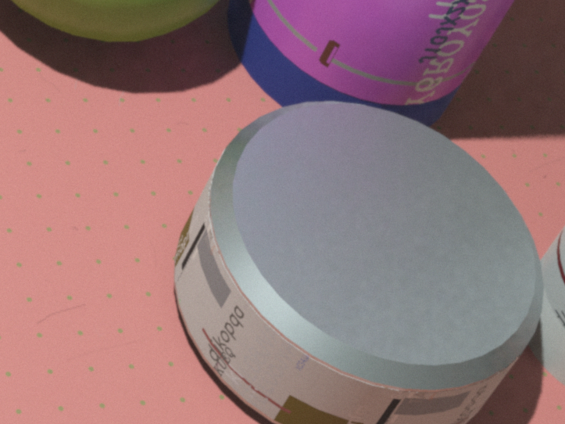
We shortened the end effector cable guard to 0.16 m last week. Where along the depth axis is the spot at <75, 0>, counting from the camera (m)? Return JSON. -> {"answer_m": 0.55}
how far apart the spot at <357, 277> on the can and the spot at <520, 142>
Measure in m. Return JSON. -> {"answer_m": 0.12}
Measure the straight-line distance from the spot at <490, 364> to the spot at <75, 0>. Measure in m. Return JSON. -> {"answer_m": 0.13}
